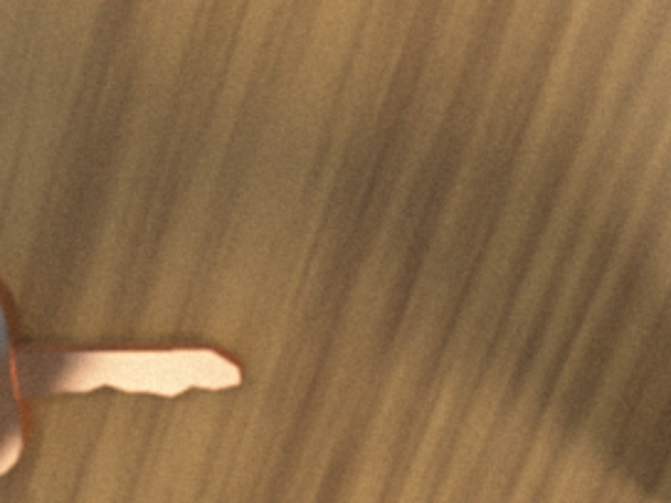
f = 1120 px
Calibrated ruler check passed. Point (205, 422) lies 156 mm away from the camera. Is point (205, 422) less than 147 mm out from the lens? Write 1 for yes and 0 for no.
0
